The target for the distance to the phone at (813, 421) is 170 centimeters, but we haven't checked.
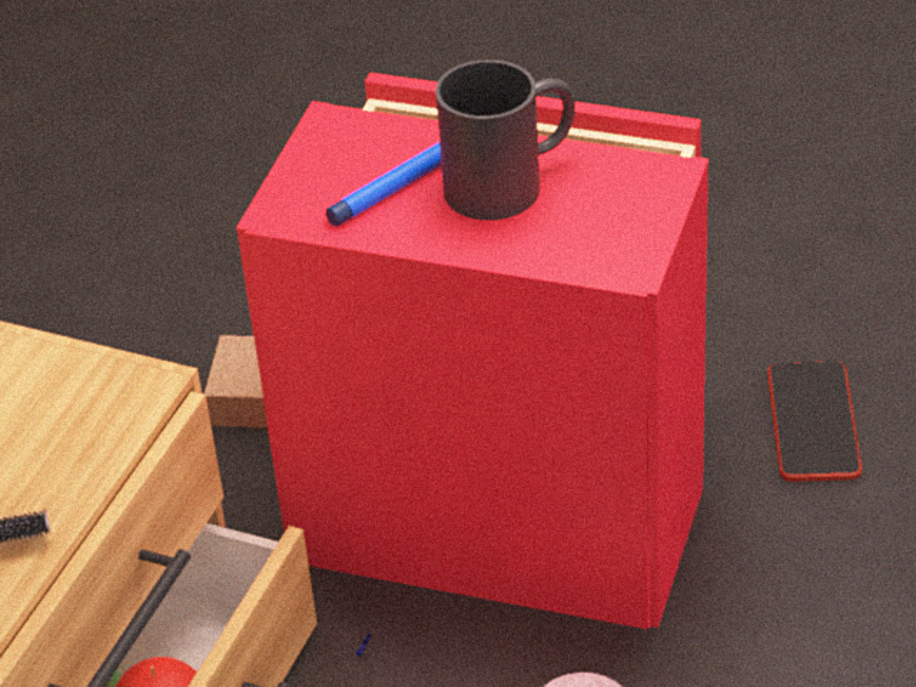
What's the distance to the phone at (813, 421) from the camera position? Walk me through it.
True size ≈ 7.0 cm
Edges: (775, 426), (853, 416)
Size in the image = sqrt((853 - 775)^2 + (426 - 416)^2) = 79 px
Focal length ≈ 2350 px
Distance from the camera = focal length * true size / size in the image = 2350 * 7.0 / 79 = 208.2 cm
